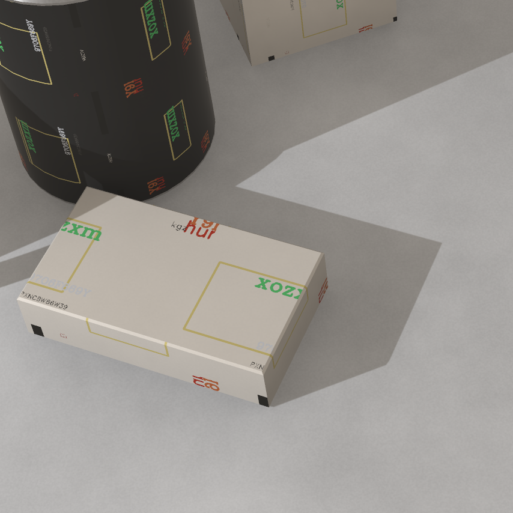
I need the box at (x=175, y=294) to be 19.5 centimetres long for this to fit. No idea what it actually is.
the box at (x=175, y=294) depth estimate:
54.9 centimetres
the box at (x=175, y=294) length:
9.3 centimetres
